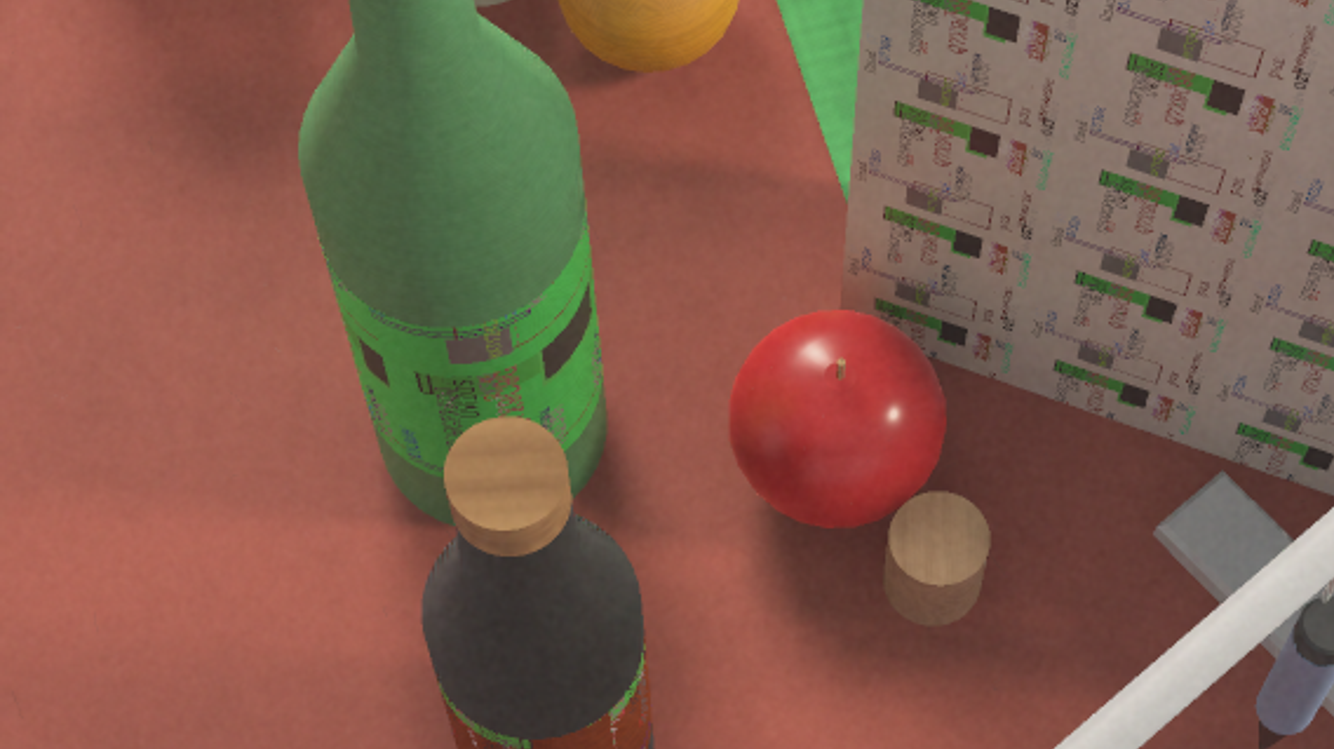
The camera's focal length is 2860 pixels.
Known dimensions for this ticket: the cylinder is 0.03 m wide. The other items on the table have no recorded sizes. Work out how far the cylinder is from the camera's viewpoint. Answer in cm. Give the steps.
Real size = 3.0 cm (given)
Opposite edges: (888, 549), (982, 568)
Size in the image = √((982 − 888)² + (568 − 549)²) = 96 px
Distance from the camera = focal length × real size ÷ size in the image = 2860 × 3.0 ÷ 96 = 89.4 cm
